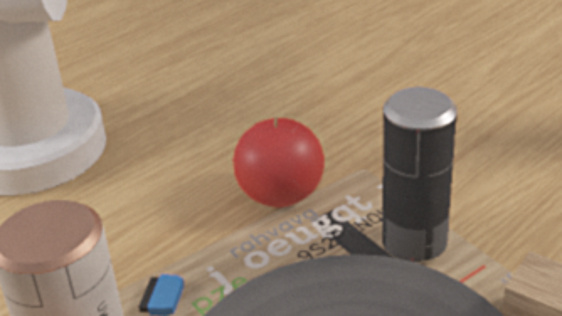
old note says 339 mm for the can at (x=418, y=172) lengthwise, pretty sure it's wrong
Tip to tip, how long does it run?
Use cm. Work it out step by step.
Depth ≈ 62.4 cm
Edges: (414, 261), (421, 88)
Span in pixels = √((421 − 414)² + (261 − 88)²) = 173 px
Focal length ≈ 830 px
Real span = depth × span in pixels ÷ focal length = 62.4 × 173 ÷ 830 = 13.0 cm
